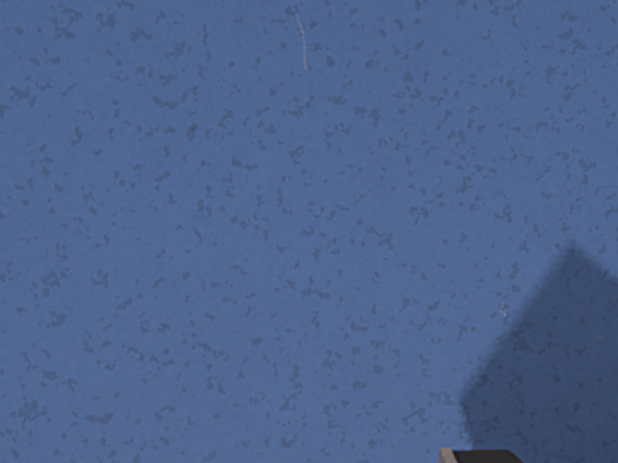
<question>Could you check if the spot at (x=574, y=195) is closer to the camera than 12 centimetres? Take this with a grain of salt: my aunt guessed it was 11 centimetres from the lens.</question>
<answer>No.</answer>
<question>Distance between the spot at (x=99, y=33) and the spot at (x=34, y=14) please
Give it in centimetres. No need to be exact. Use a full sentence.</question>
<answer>Taking depth into account, the spot at (x=99, y=33) and the spot at (x=34, y=14) are 1 centimetre apart.</answer>
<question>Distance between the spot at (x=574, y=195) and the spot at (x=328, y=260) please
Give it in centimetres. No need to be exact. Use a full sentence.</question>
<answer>Measured in 3D, the distance from the spot at (x=574, y=195) to the spot at (x=328, y=260) is 4 centimetres.</answer>
